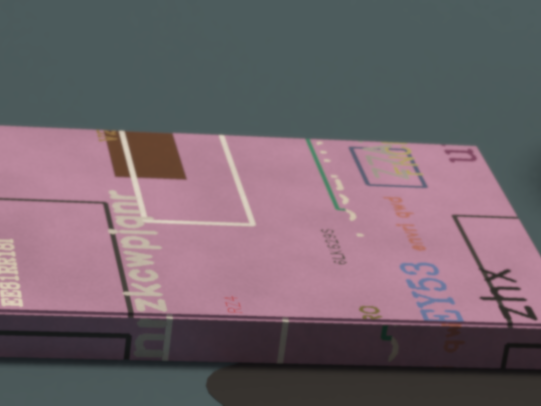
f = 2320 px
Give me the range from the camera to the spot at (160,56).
815 millimetres.
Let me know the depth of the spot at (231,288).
632 millimetres.
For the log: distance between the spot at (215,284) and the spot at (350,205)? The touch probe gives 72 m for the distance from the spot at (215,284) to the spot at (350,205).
That 72 m doesn't fit this picture. I'd estimate 72 millimetres.
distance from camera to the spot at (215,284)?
633 millimetres.
